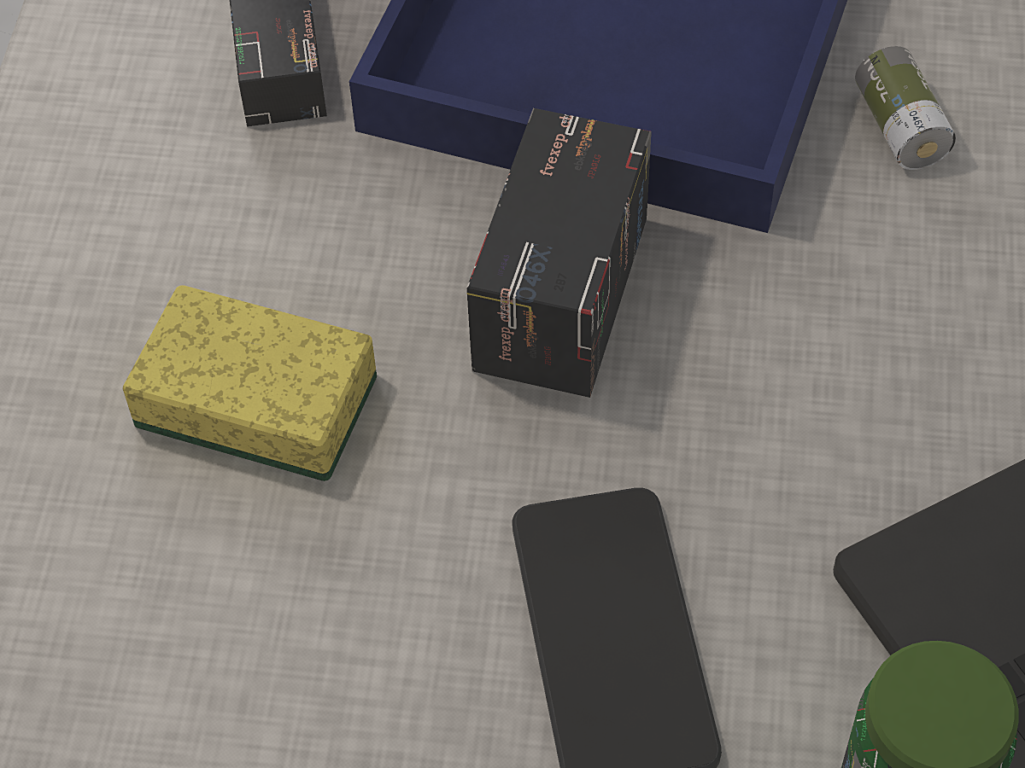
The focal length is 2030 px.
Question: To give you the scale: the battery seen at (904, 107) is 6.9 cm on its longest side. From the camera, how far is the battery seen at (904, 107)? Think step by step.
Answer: Real span ≈ 6.9 cm (from the question)
Opposite edges: (874, 52), (934, 163)
Apparent span = √((934 - 874)² + (163 - 52)²) = 126 px
Depth = focal length × real span / apparent span = 2030 × 6.9 / 126 = 111.2 cm
